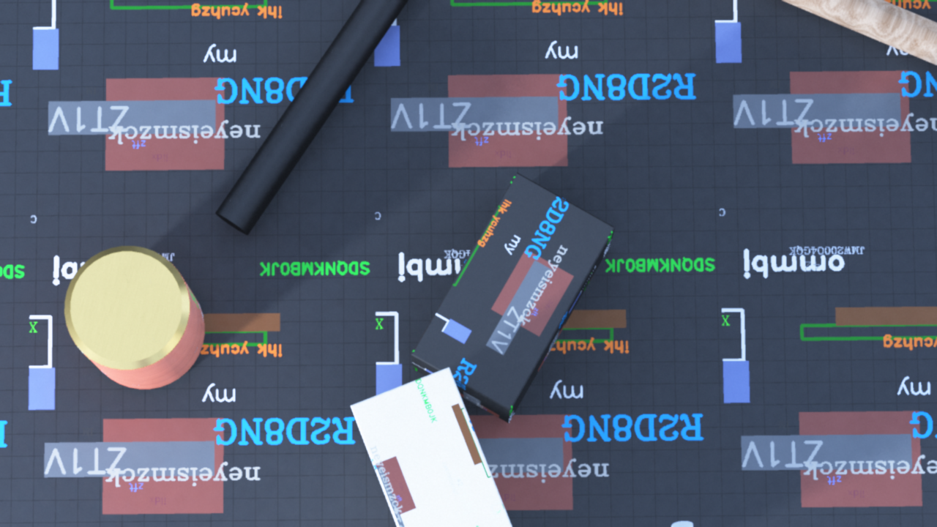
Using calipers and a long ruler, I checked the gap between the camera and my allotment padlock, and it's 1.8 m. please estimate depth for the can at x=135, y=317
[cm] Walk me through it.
Real size ≈ 7.3 cm
Opposite edges: (91, 361), (179, 273)
Size in pixels = √((179 - 91)² + (361 - 273)²) = 124 px
Focal length ≈ 3030 px
Depth = focal length × real size / size in pixels = 3030 × 7.3 / 124 = 178.4 cm
